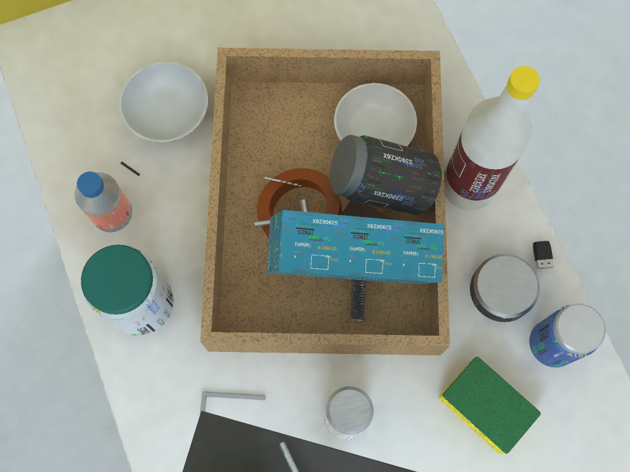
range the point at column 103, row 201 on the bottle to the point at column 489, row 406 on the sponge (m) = 0.54
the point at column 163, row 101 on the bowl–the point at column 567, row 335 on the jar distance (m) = 0.627
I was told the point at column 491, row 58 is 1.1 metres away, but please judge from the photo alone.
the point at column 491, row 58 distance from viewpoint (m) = 1.871
